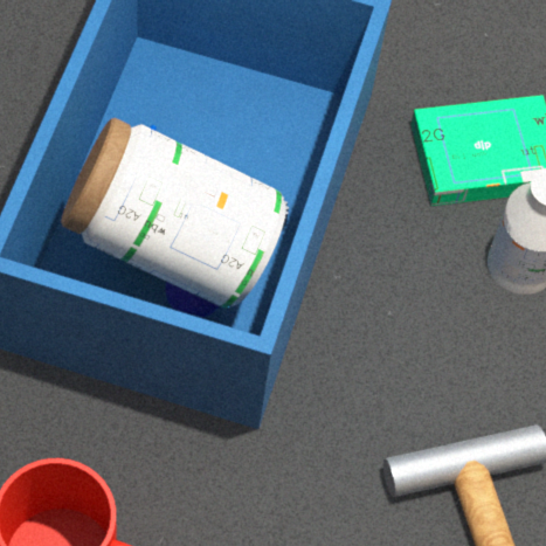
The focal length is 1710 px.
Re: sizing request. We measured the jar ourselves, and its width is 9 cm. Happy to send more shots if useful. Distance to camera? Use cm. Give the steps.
Physical size = 9.0 cm (given)
Edge pixels: (147, 272), (203, 155)
Size in the image = √((203 − 147)² + (272 − 155)²) = 130 px
Depth = focal length × physical size ÷ size in the image = 1710 × 9.0 ÷ 130 = 118.4 cm
